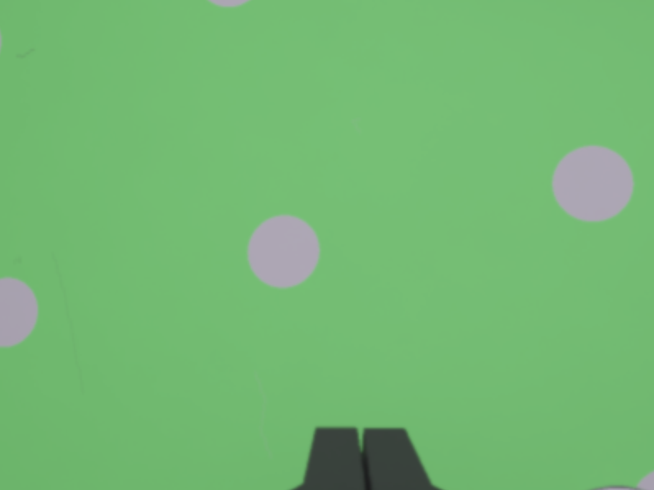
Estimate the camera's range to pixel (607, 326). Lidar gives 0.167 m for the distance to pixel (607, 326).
The depth is 0.167 m.
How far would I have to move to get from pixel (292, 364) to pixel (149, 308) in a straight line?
It comes to 0.036 m.
